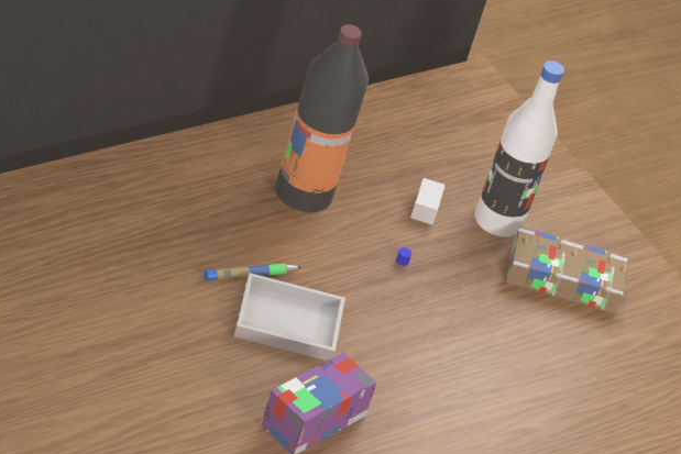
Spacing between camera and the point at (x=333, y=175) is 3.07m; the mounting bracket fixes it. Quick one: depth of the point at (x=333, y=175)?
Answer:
3.07m
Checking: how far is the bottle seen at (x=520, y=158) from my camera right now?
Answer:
3.06m
